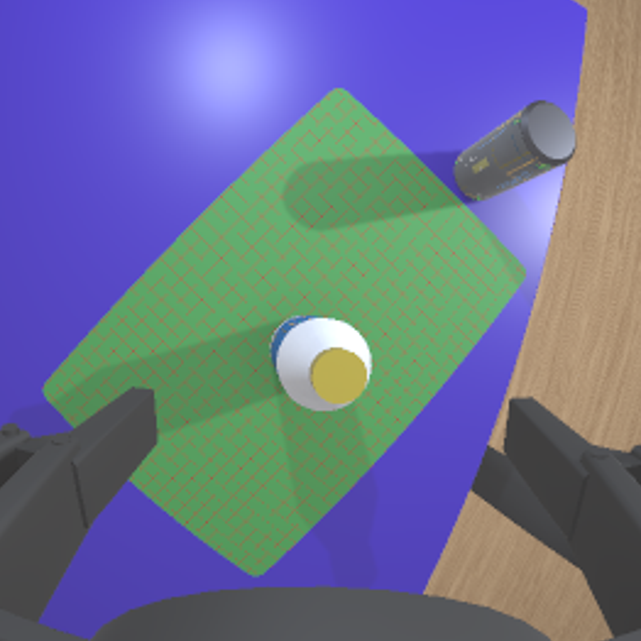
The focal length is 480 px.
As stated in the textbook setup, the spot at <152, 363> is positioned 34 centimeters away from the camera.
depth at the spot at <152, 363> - 34 centimeters
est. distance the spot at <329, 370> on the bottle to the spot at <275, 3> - 31.8 centimeters
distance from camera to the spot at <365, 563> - 36.9 centimeters
